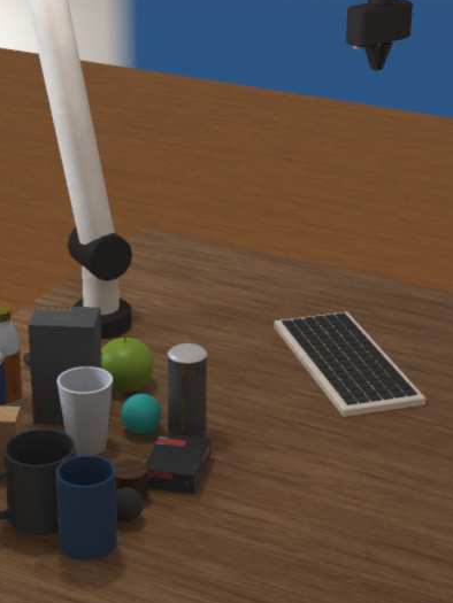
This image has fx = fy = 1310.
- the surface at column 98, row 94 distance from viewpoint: 20.9 feet
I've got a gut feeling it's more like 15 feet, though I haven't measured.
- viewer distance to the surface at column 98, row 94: 20.9 feet
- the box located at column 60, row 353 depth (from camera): 5.9 feet
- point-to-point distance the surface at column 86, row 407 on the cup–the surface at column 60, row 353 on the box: 0.3 feet
